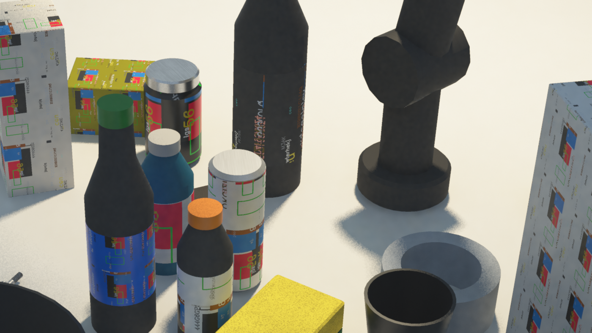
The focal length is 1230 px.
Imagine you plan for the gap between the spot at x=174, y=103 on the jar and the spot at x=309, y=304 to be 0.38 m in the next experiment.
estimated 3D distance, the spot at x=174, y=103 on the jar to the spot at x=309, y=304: 0.31 m
